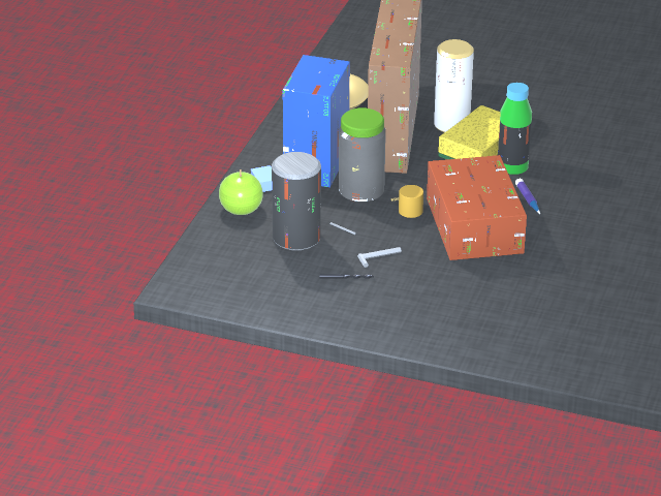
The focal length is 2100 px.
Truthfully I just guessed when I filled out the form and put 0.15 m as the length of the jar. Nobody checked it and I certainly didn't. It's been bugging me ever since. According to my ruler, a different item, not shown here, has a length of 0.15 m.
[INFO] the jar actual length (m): 0.13
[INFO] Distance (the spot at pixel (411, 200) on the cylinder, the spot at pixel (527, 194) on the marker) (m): 0.17
